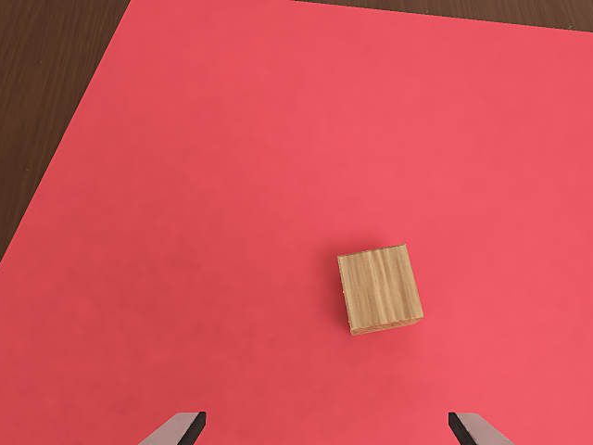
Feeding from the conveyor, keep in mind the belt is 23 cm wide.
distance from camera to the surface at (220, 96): 24 cm.
